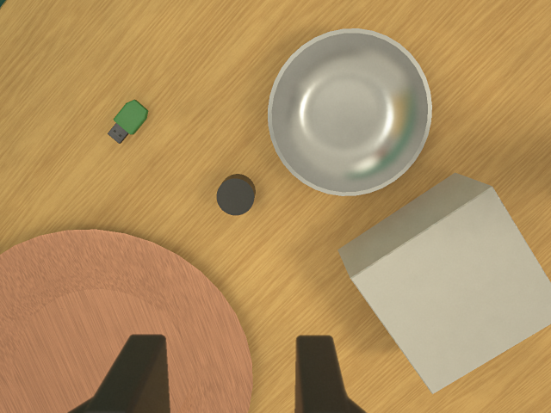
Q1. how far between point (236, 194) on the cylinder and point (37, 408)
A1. 10.8 inches

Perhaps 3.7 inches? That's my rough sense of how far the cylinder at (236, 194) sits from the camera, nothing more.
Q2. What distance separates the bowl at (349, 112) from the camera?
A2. 14 inches

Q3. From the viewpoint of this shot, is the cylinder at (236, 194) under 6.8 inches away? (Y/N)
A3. N

